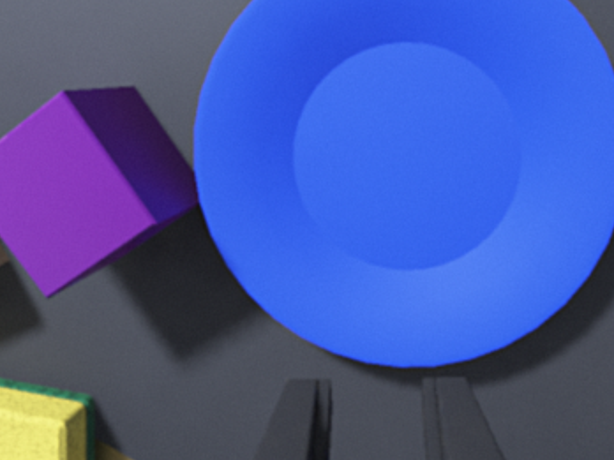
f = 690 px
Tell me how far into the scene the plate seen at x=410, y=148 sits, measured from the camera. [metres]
0.239 metres
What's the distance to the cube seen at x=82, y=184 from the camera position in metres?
0.22 metres
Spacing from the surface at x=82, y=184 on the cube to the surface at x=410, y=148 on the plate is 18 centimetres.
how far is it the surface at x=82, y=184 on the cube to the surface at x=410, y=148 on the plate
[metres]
0.18 metres
